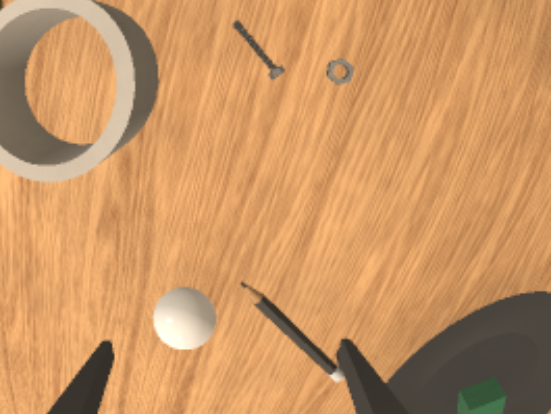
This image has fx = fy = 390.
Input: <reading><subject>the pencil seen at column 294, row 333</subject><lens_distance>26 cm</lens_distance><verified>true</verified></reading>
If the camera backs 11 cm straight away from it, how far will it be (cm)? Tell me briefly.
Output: It works out to 37 cm.
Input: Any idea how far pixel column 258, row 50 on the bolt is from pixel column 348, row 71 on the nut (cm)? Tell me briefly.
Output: 4.9 cm
